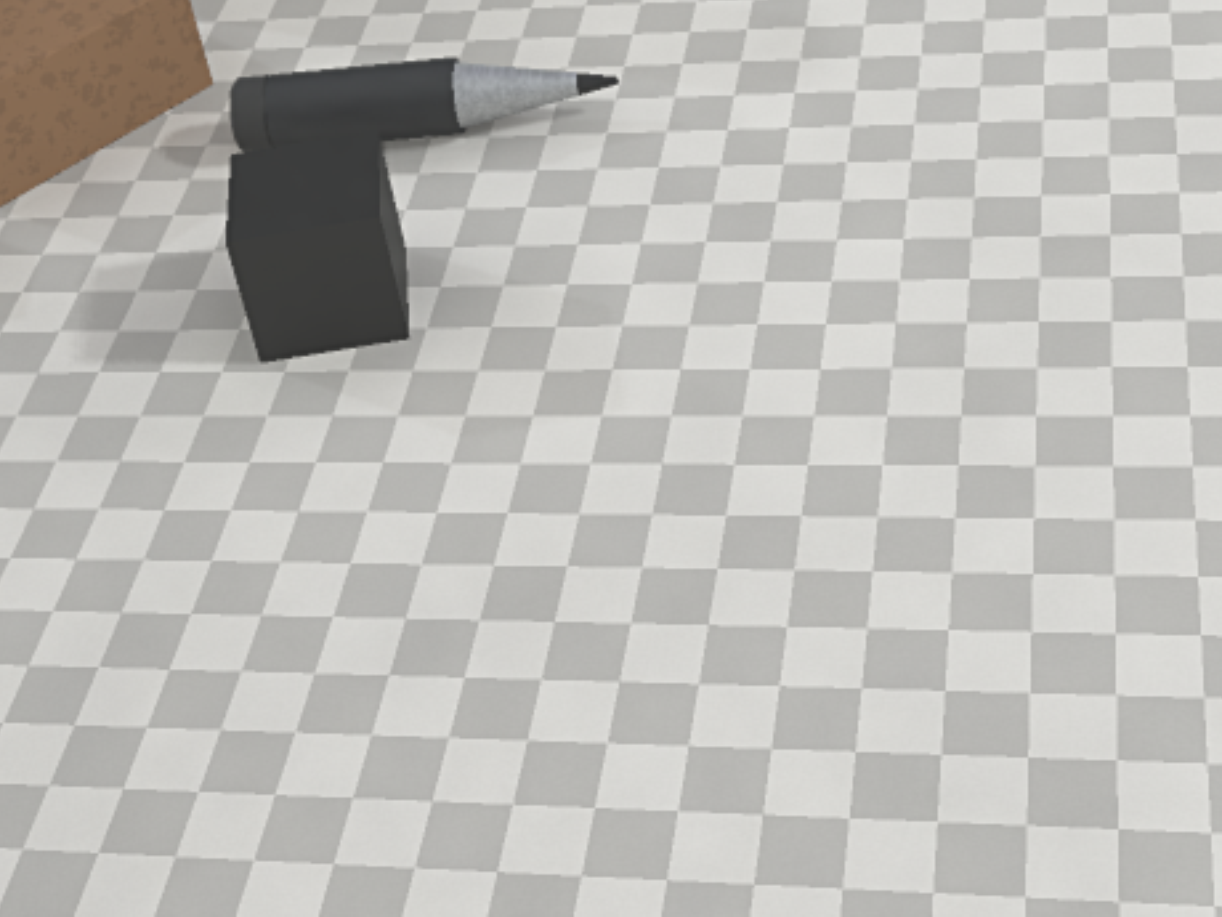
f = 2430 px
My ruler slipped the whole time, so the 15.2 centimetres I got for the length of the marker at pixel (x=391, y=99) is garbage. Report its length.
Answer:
8.9 centimetres
